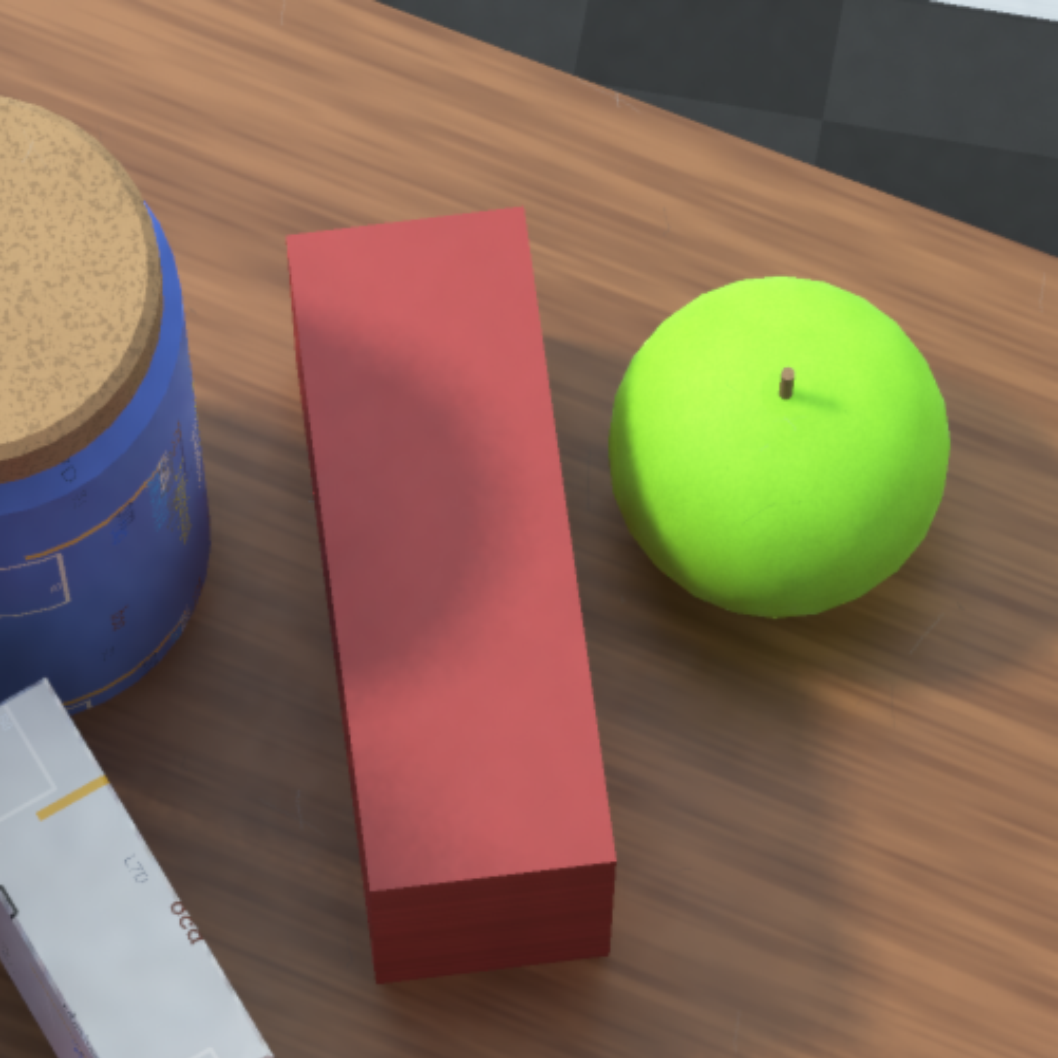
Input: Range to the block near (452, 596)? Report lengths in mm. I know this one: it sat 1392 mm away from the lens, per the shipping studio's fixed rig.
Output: 1392 mm
